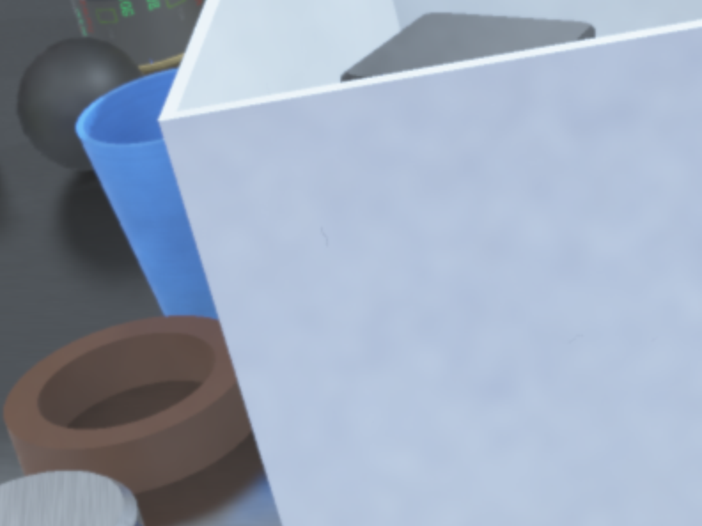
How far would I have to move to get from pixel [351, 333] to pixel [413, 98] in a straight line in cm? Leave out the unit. 8.7
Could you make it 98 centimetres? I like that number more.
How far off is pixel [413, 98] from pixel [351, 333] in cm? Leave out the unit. 8.7
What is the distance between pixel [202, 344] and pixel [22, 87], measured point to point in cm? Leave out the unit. 27.3
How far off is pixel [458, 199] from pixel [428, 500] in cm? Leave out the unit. 11.4
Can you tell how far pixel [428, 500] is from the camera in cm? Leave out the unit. 92.5
